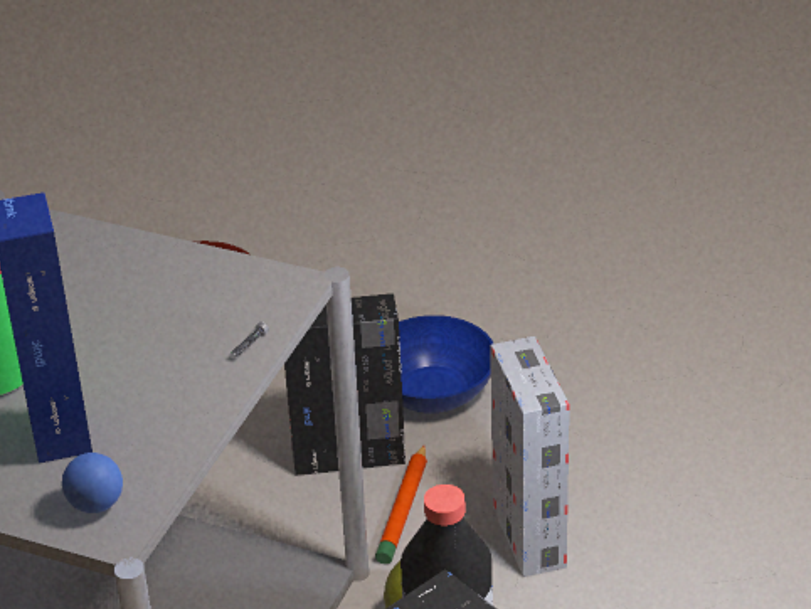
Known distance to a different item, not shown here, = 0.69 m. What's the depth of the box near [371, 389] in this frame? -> Approximately 1.88 m.
